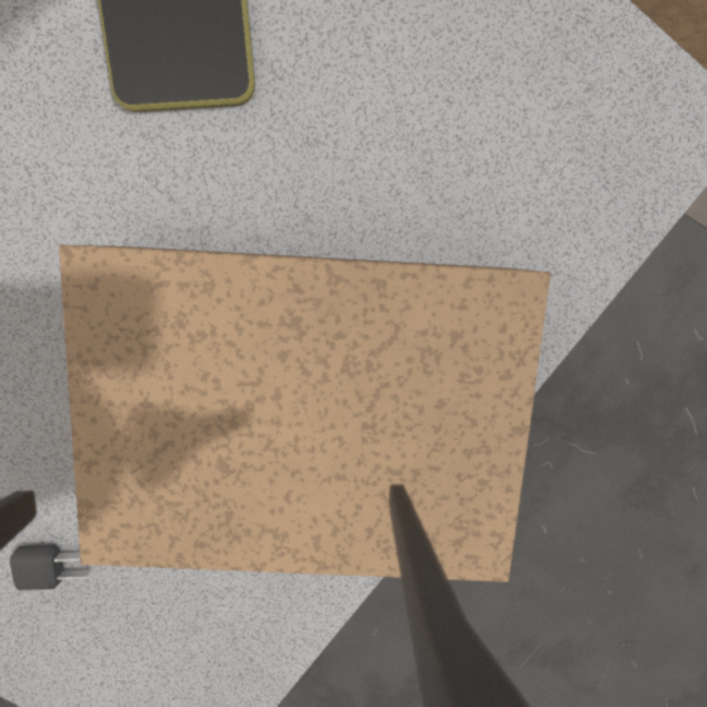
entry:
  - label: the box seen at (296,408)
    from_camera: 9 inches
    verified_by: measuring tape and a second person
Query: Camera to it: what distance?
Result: 9 inches
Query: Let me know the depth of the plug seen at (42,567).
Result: ~11.8 inches
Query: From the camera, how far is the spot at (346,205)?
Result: ~10.7 inches
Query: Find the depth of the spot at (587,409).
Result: ~11.8 inches
